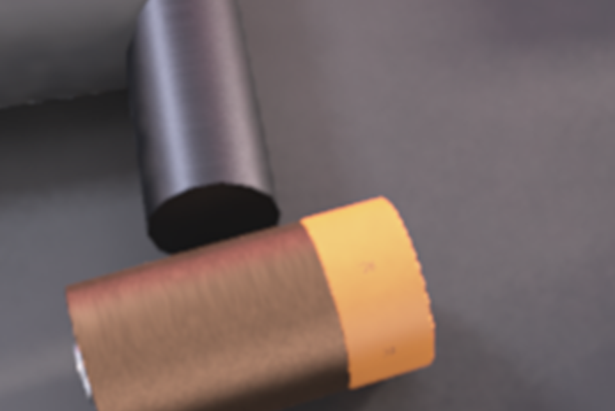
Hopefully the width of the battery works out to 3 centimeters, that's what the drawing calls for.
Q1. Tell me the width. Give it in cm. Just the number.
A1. 3.1

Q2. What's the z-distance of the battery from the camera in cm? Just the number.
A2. 21.8

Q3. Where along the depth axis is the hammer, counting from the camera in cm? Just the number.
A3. 26.4

